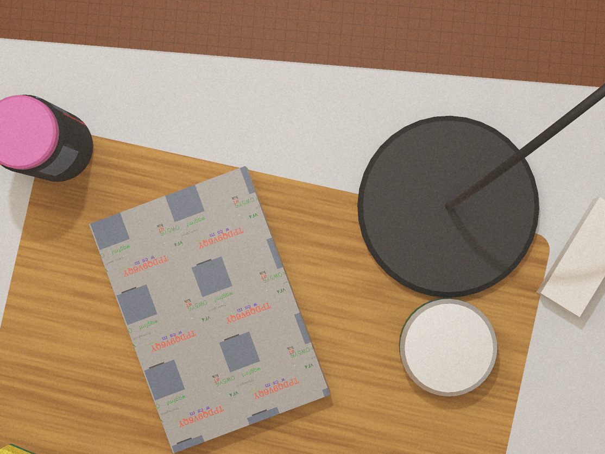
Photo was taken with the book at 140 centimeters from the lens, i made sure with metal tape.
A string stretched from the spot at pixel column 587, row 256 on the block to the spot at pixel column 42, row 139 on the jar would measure 57.4 centimeters.
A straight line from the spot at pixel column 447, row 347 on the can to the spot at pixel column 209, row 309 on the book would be 25.5 centimeters long.
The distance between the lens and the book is 140 centimeters.
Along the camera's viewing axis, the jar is 126.2 centimeters out.
